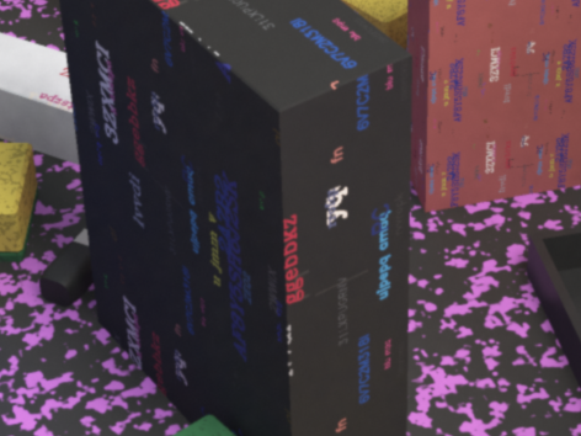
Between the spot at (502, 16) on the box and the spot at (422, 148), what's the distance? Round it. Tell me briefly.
About 9 cm.
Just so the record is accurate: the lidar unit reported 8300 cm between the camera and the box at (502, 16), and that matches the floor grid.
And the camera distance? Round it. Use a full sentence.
I think there's been a mix-up: it looks like 100 cm, not 8300 cm.
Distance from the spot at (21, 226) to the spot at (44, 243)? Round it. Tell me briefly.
Somewhere around 2 cm.
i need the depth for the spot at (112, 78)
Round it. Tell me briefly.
Somewhere near 87 cm.
